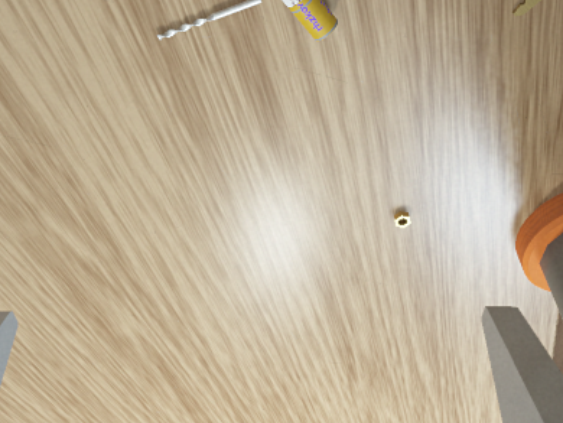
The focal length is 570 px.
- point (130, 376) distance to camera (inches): 19.9
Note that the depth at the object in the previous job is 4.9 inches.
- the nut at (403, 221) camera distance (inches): 14.7
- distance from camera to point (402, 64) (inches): 11.8
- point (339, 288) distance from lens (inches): 16.7
